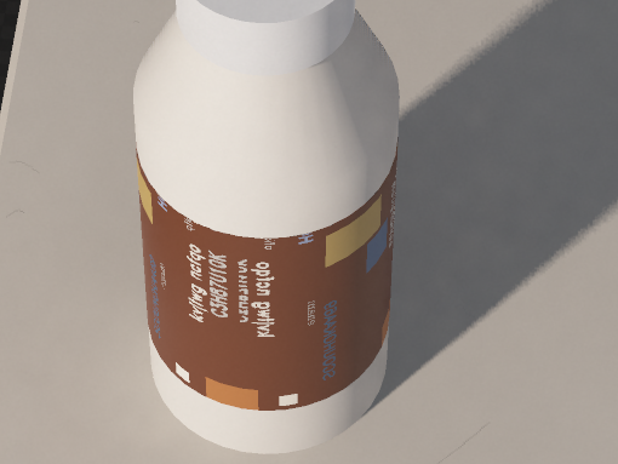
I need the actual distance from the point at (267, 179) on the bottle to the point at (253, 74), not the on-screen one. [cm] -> 2.1 centimetres
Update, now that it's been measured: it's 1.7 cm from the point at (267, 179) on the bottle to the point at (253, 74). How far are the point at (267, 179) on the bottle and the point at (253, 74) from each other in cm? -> It comes to 1.7 centimetres.
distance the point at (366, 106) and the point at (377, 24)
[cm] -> 10.8 centimetres
